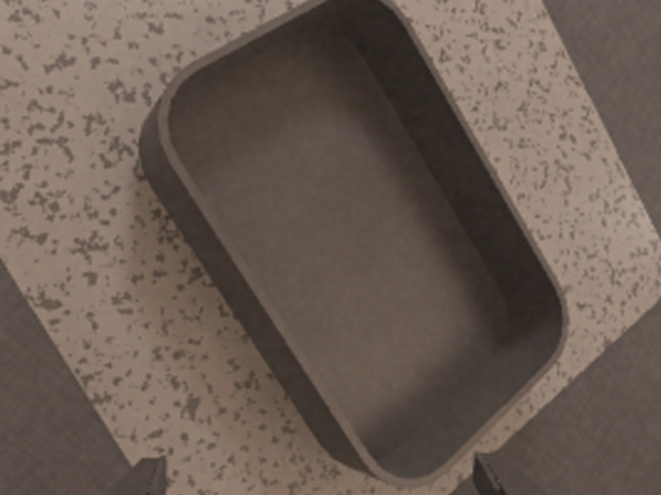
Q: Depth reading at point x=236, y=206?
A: The depth of point x=236, y=206 is 10.9 inches.
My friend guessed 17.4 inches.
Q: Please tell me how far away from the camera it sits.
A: The z-distance from the camera to point x=236, y=206 is 10.9 inches.
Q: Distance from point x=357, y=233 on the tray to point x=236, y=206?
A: Going straight from point x=357, y=233 on the tray to point x=236, y=206 covers 2.3 inches.
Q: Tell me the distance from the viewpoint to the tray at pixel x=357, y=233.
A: The depth at the tray at pixel x=357, y=233 is 11.8 inches.
